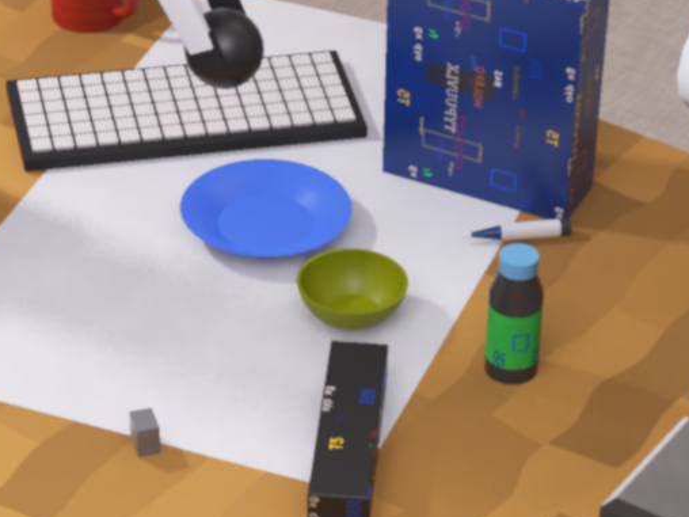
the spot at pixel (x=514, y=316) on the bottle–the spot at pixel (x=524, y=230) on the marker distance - 0.7 feet
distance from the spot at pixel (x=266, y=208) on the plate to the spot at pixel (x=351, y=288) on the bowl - 0.4 feet
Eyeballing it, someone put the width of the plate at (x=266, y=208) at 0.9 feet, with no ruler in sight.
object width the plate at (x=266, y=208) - 0.5 feet
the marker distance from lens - 7.2 feet
